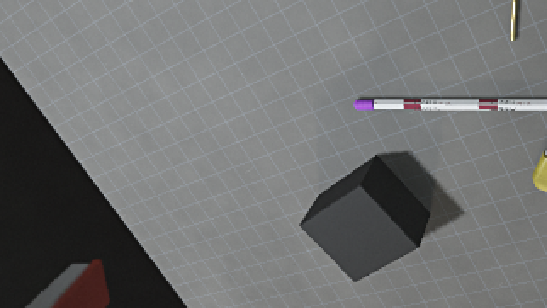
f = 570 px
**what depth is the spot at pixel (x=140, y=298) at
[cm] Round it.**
About 76 cm.

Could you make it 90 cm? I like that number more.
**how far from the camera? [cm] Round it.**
About 76 cm.

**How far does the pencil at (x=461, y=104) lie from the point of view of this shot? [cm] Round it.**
About 35 cm.

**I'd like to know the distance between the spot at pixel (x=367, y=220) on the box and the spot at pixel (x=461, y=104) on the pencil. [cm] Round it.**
About 10 cm.

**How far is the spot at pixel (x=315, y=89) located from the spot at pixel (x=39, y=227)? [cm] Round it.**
About 42 cm.

